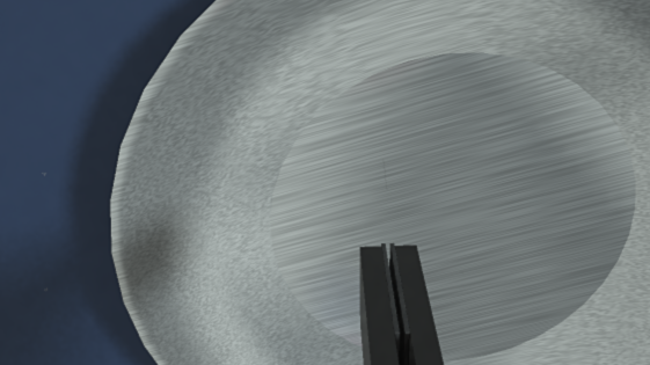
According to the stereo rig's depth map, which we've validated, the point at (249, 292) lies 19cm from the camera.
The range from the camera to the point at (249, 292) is 19cm.
